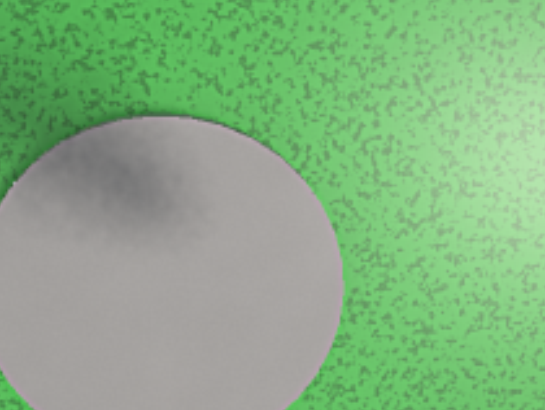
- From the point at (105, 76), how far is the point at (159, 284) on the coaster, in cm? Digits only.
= 5
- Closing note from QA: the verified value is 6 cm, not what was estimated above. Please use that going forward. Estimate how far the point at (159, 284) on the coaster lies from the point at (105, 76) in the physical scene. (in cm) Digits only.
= 6
